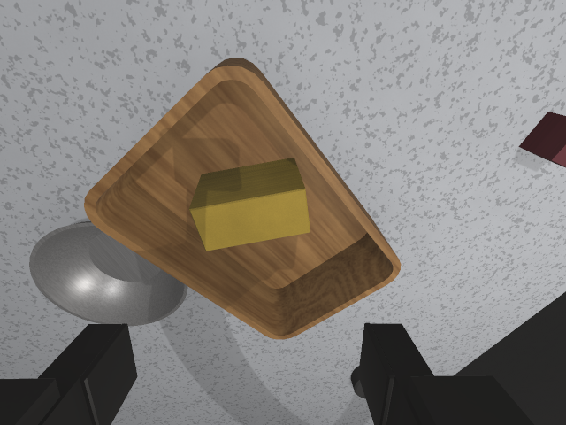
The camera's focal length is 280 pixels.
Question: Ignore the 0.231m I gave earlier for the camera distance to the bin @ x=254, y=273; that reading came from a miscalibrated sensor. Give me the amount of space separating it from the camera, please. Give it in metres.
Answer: 0.287 metres.

